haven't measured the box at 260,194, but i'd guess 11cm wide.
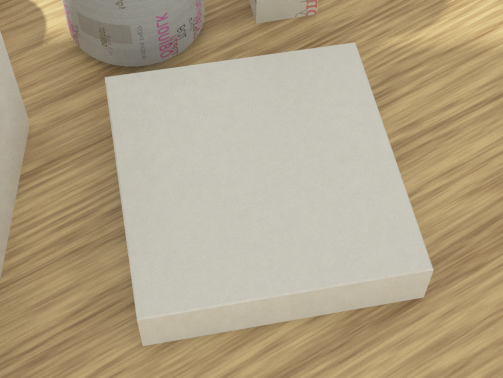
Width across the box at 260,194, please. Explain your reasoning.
Distance from the camera ≈ 42.0 cm
Edges: (122, 211), (397, 166)
Apparent size = sqrt((397 - 122)^2 + (211 - 166)^2) = 279 px
Focal length ≈ 900 px
True size = distance from the camera * apparent size / focal length = 42.0 * 279 / 900 = 13.0 cm
